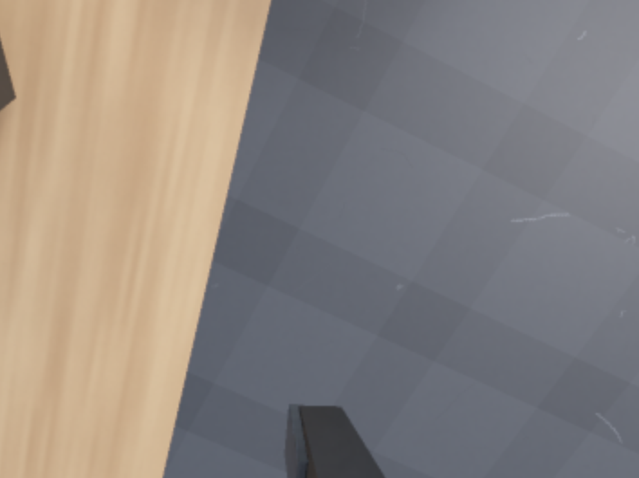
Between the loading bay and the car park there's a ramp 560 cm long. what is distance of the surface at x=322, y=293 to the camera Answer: 24.5 cm, roughly.
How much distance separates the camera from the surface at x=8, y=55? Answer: The depth is 21.5 cm.
